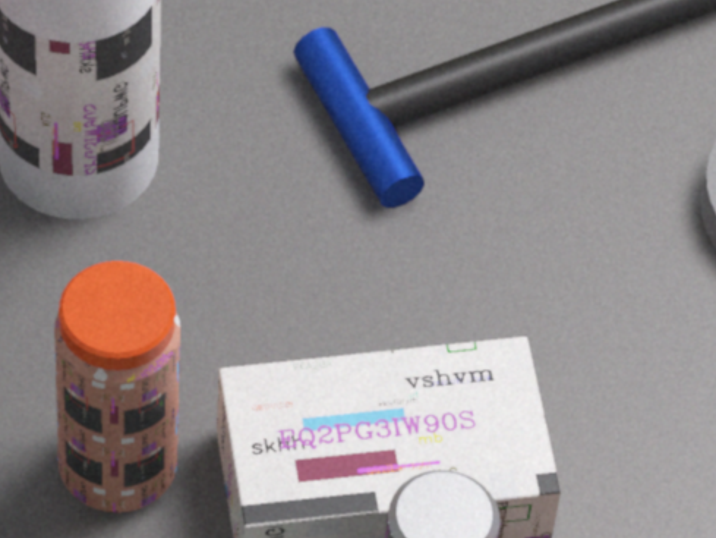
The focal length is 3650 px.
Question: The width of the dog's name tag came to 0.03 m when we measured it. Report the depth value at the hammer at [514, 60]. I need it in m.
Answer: 2.02

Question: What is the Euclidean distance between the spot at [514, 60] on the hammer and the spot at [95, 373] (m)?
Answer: 0.37

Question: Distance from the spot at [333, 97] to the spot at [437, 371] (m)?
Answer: 0.21

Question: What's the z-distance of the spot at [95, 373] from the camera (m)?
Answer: 1.76

